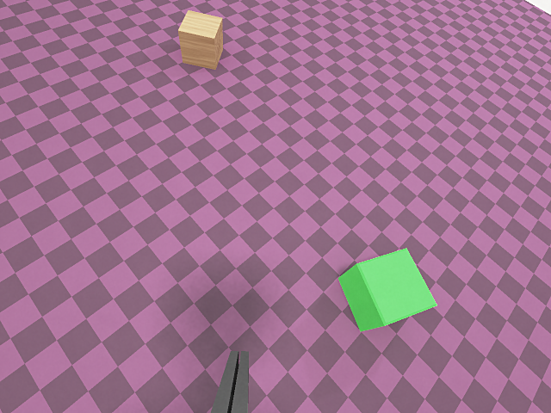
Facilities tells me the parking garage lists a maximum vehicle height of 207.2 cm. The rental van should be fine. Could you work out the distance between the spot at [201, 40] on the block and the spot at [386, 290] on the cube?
about 23.7 cm

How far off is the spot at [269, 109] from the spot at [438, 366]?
about 22.3 cm

